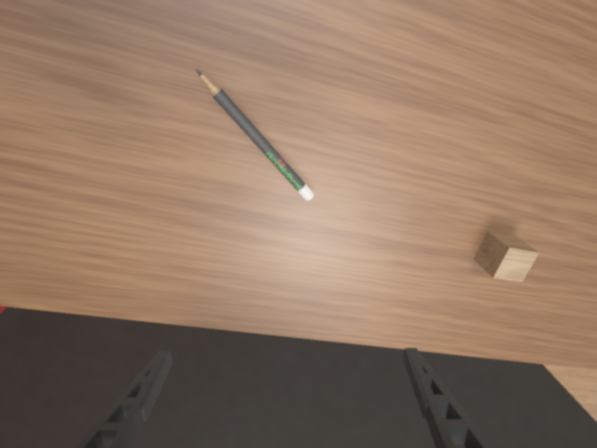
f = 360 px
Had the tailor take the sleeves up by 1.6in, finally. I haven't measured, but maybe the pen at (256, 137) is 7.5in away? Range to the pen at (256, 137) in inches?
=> 9.2
